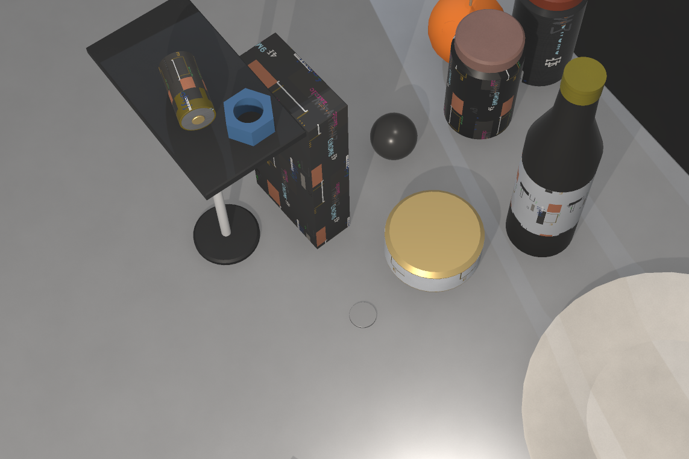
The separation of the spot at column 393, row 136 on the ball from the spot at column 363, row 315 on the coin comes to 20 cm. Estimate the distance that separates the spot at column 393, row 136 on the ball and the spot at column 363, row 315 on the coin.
20 cm.
